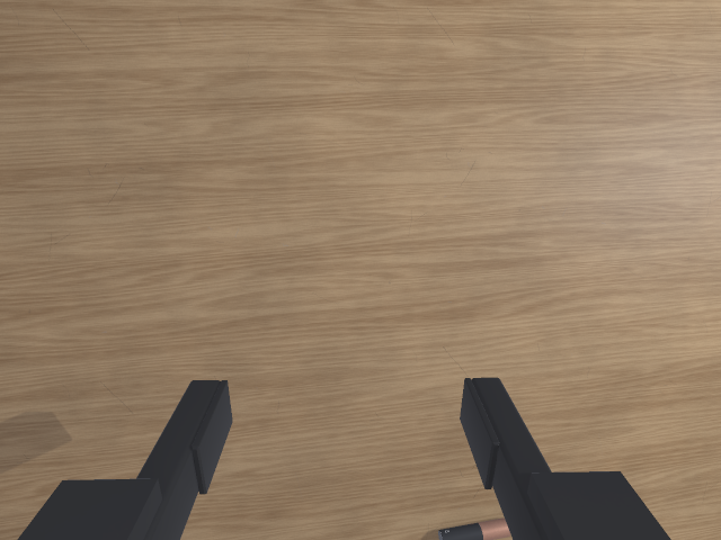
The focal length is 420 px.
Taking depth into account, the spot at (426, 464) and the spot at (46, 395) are 224 mm apart.
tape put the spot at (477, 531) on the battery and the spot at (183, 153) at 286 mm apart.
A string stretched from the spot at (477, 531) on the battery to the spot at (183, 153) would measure 286 mm.
